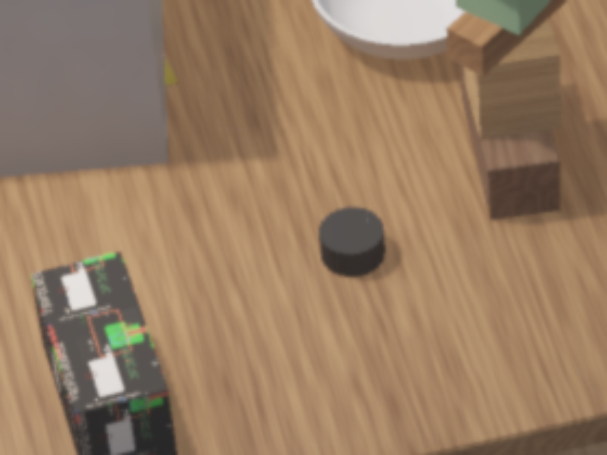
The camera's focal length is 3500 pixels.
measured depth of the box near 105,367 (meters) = 2.27
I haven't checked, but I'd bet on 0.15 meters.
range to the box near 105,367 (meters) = 2.27
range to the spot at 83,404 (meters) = 2.25
